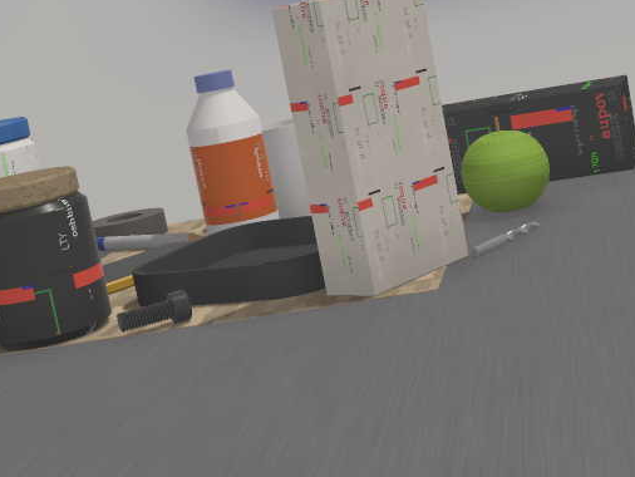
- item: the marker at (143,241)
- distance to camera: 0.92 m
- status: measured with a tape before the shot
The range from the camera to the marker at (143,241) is 0.92 m.
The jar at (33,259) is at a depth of 0.674 m.
